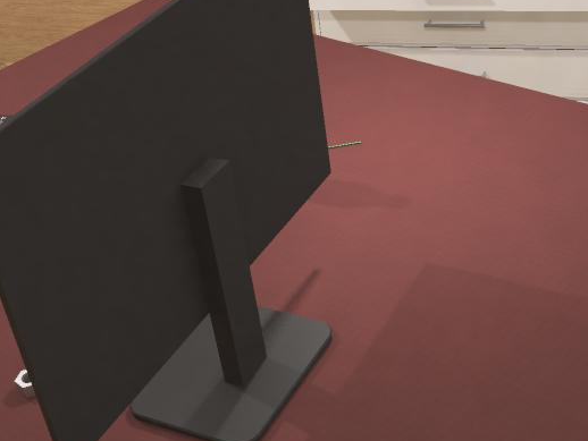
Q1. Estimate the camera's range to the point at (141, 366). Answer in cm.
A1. Around 107.2 cm

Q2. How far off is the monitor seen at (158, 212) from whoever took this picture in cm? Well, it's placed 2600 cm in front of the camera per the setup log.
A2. That 2600 cm doesn't fit this picture. I'd estimate 105.3 cm.

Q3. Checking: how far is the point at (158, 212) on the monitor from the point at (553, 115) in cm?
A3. Around 81.8 cm

